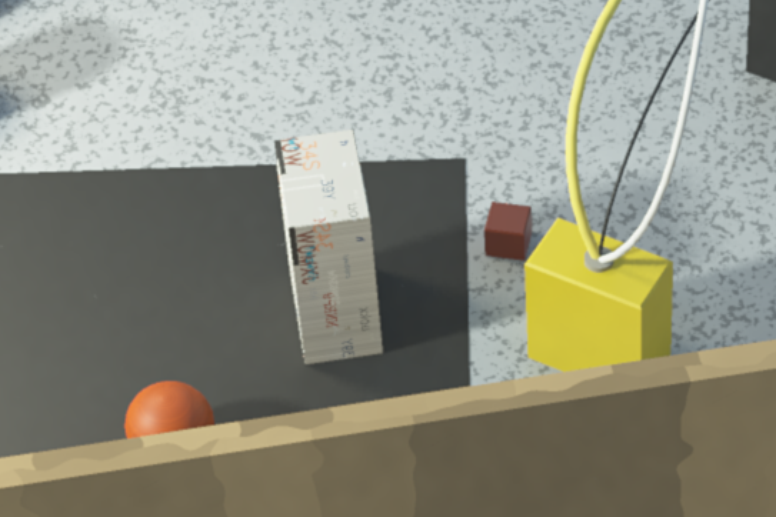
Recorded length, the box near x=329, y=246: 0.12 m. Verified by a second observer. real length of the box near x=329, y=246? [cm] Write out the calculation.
Physical span = 12.0 cm (your figure)
No estimate is needed, so the answer is 12.0 cm.
